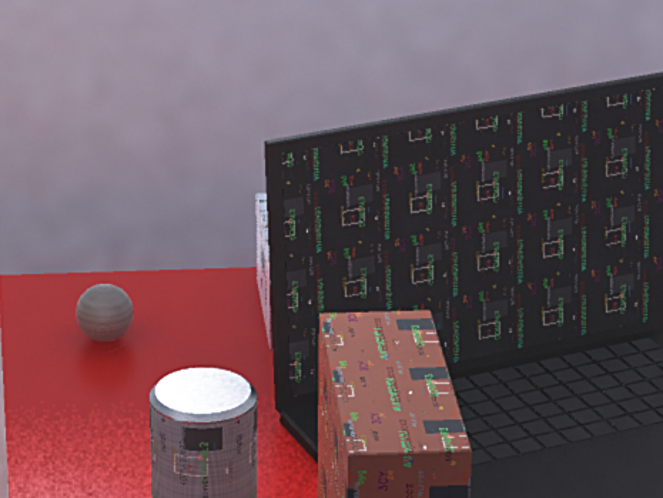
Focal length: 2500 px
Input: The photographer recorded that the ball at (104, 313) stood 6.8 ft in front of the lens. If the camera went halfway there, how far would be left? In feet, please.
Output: That would be 3.4 ft.
